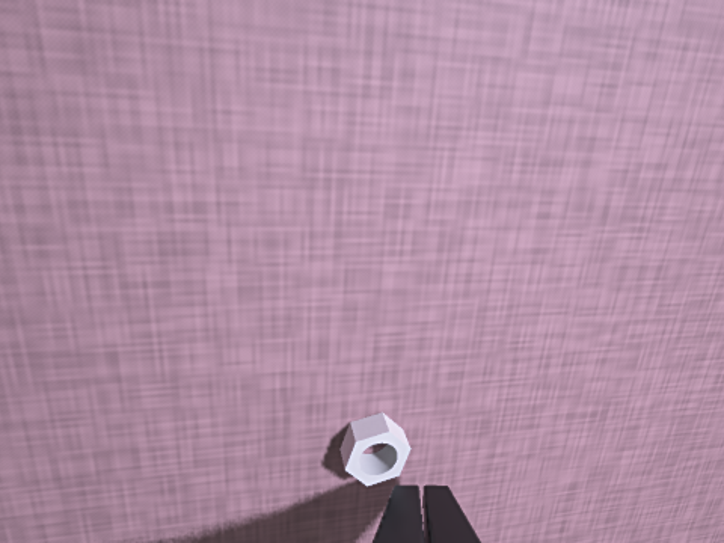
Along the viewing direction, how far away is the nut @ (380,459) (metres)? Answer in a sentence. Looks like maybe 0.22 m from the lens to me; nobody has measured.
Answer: Along the camera's viewing axis, the nut @ (380,459) is 0.15 m out.
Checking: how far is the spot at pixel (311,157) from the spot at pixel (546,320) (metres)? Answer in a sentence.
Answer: The distance from the spot at pixel (311,157) to the spot at pixel (546,320) is 0.08 m.
